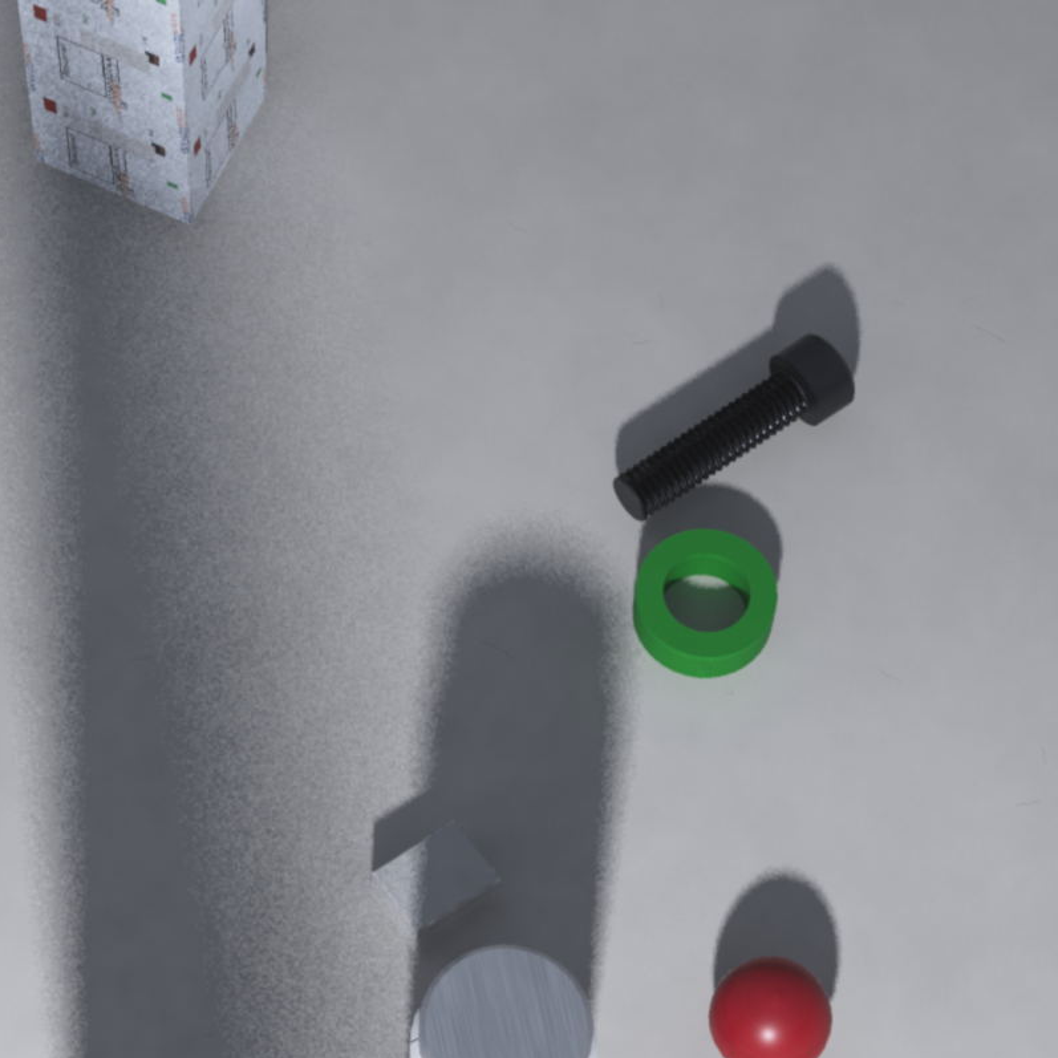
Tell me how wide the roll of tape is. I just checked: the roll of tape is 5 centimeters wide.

5 centimeters

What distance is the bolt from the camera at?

153 centimeters

